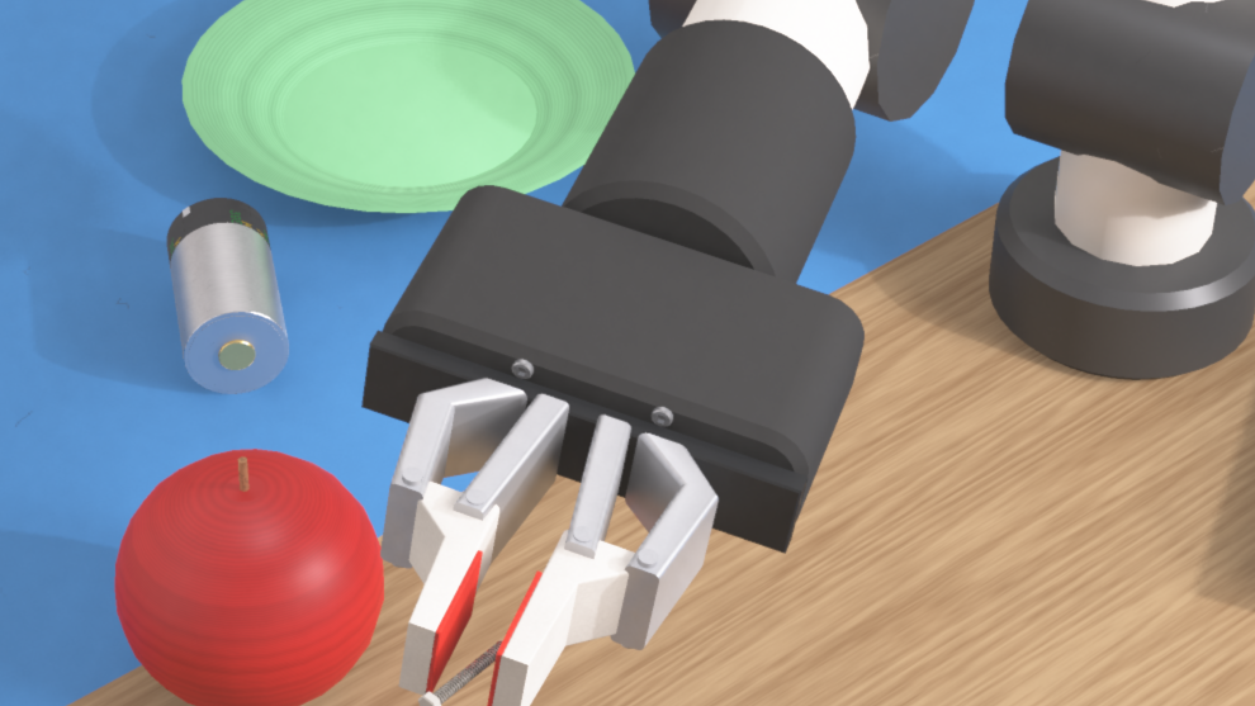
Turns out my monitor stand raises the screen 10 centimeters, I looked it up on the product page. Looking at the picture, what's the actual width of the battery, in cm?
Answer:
Looks like 3.2 centimeters.
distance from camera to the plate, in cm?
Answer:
I'd estimate 112.8 centimeters.
